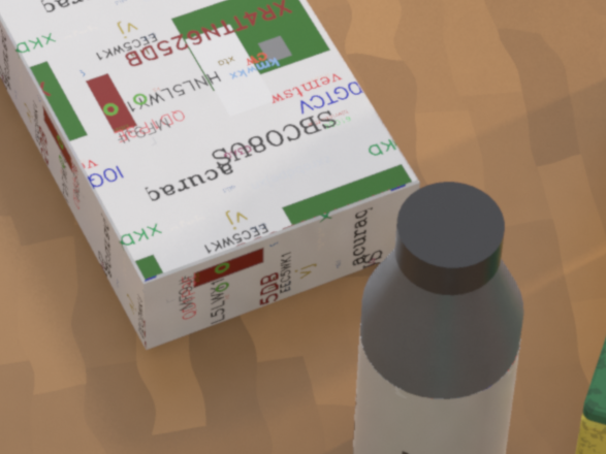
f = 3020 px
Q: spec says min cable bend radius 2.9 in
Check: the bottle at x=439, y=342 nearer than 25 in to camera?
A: no
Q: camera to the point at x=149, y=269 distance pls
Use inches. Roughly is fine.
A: approximately 37 in
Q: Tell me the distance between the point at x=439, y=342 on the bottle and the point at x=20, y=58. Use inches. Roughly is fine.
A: approximately 8 in
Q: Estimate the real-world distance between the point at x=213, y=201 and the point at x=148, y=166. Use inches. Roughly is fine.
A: approximately 1 in
